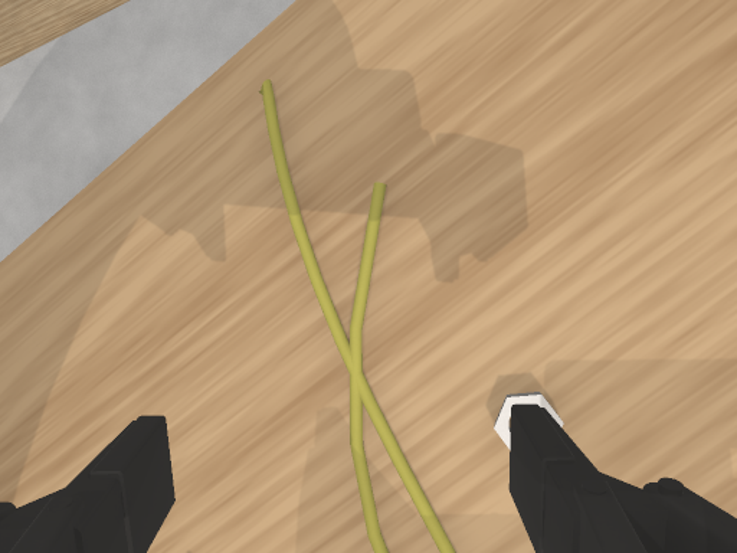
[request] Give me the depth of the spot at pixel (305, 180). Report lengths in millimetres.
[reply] Approx. 296 millimetres.
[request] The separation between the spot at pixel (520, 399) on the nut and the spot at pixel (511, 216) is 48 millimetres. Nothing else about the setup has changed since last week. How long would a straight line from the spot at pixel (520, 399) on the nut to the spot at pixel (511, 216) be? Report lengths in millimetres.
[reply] 48 millimetres.
